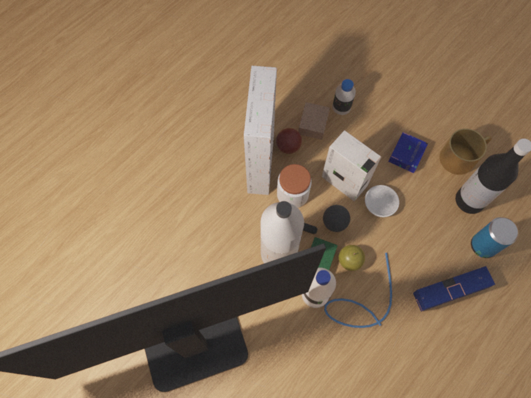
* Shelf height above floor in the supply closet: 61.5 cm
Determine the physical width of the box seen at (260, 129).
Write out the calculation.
Distance from the camera ≈ 107.2 cm
Endpoints: (244, 129), (273, 131)
Size in pixels = sqrt((273 - 244)^2 + (131 - 129)^2) = 29 px
Focal length ≈ 530 px
Actual size = distance from the camera * size in pixels / focal length = 107.2 * 29 / 530 = 5.9 cm
